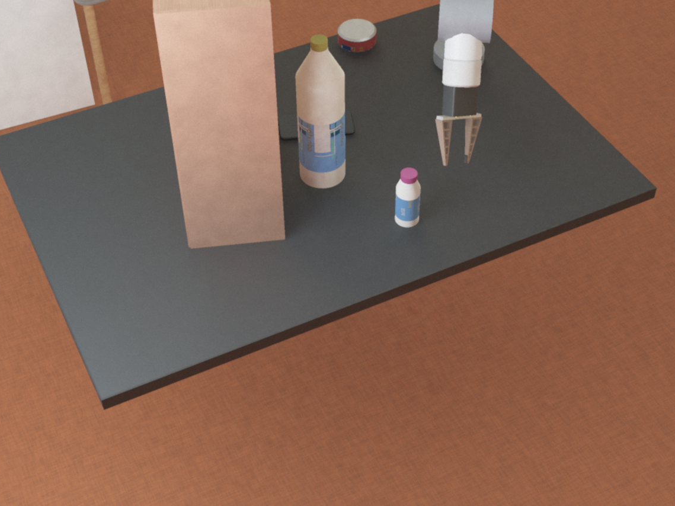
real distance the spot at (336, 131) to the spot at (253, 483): 0.94 metres.
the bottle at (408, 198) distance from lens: 2.01 metres.
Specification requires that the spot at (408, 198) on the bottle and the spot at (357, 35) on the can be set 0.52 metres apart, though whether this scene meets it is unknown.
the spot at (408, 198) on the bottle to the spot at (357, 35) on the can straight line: 0.56 metres.
